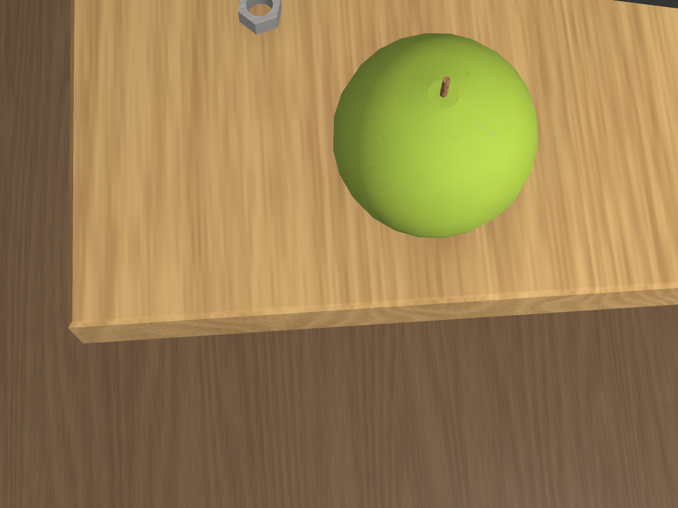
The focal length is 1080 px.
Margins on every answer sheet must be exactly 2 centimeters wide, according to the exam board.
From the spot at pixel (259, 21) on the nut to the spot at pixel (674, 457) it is 89.5 centimeters.
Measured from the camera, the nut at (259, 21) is 43.6 centimeters away.
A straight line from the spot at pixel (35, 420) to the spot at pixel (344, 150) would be 90 centimeters long.
